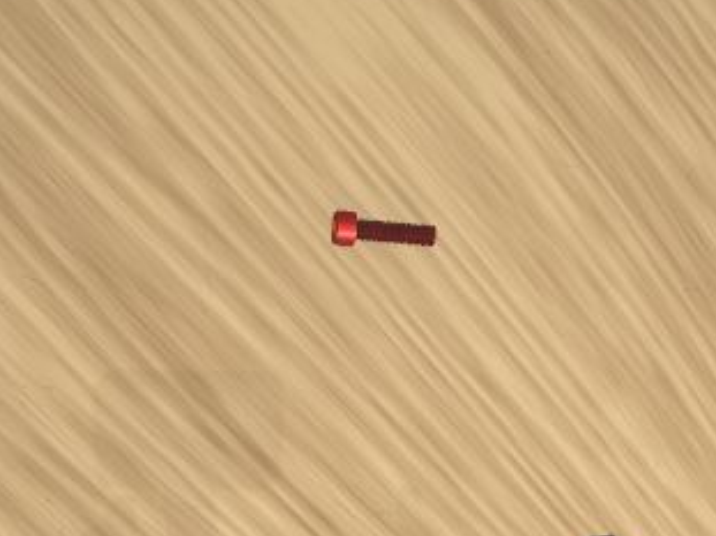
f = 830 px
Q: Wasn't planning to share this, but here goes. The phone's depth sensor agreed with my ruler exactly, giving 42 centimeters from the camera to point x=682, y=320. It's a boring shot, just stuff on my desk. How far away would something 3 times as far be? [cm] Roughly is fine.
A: 126 centimeters.
